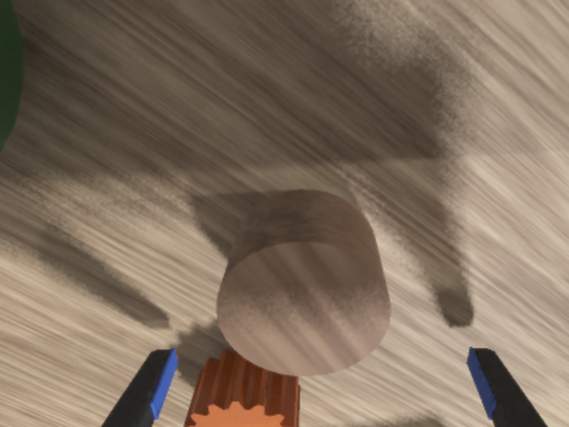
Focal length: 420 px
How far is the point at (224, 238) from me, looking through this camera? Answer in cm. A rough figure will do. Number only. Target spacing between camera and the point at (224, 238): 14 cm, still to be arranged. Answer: 12
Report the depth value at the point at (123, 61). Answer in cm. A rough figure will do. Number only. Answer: 10
